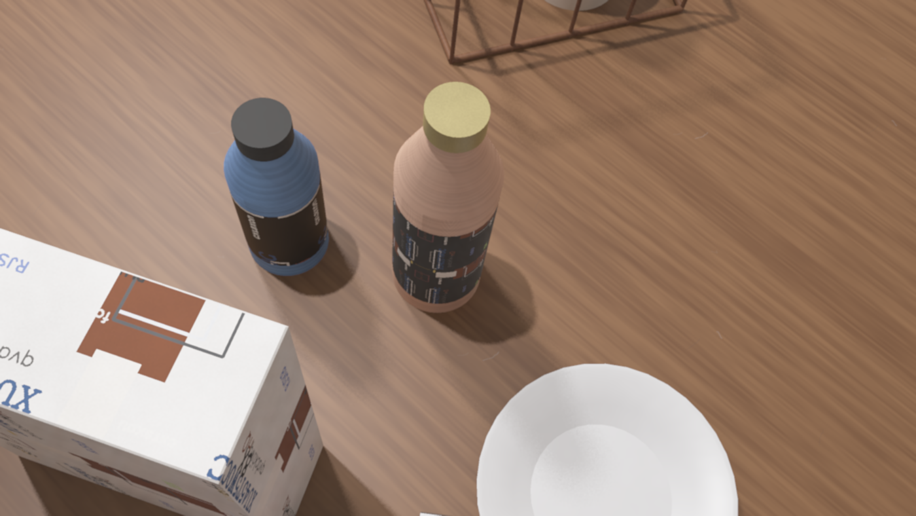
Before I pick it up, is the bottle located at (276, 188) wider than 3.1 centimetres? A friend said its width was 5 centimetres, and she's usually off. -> yes
